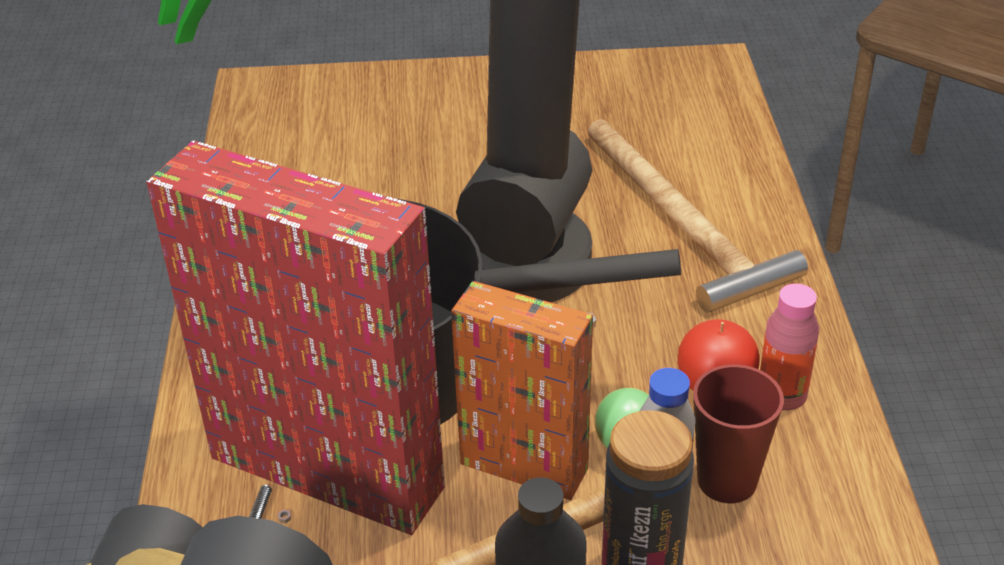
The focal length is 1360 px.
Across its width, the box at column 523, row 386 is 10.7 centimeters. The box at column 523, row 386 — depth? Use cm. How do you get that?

True size = 10.7 cm (as stated)
Edges: (456, 388), (590, 392)
Size in the image = √((590 - 456)² + (392 - 388)²) = 134 px
Distance = focal length · true size / size in the image = 1360 · 10.7 / 134 = 108.6 cm
